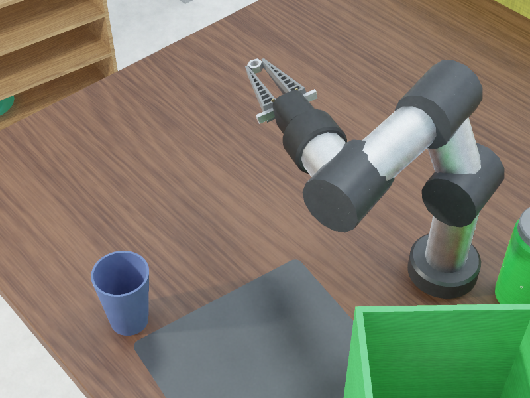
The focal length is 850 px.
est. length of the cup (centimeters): 12
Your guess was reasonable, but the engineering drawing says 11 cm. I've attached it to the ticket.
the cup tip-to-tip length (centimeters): 11
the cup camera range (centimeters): 110
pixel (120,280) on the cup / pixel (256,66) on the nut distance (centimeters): 34
